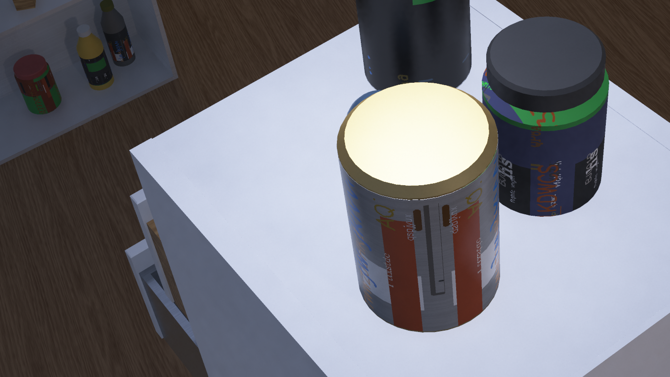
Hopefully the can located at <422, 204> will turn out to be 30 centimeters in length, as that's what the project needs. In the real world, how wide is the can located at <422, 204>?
Around 7.1 centimeters, I'd say.
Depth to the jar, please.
Close to 57.9 centimeters.
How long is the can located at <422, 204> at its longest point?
Around 12.6 centimeters, longest side.
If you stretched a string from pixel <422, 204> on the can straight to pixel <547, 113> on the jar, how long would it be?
~10 centimeters
